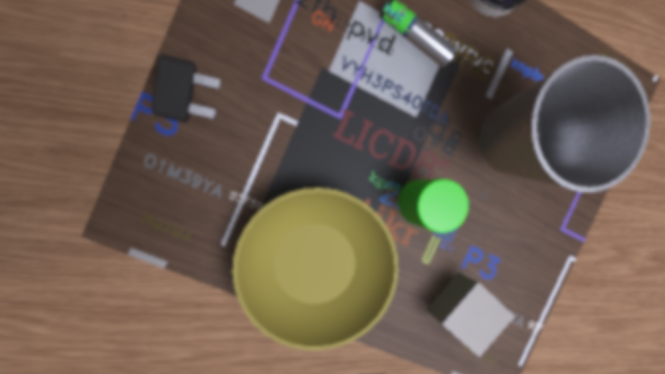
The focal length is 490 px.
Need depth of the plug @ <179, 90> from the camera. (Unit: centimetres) 37.5
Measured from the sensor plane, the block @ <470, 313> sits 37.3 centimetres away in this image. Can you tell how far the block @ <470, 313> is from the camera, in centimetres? 37.3
